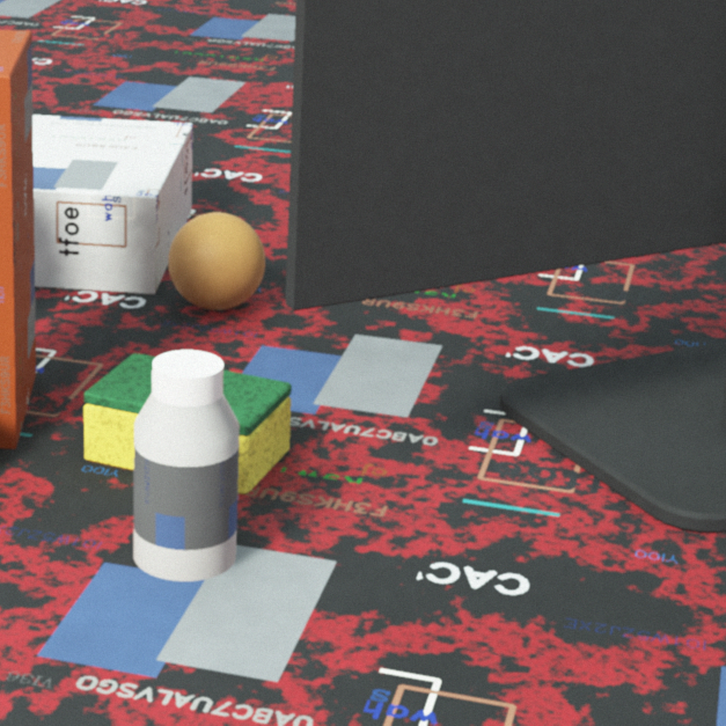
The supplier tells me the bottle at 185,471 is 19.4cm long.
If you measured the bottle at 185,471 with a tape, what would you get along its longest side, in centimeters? 19.4 centimetres
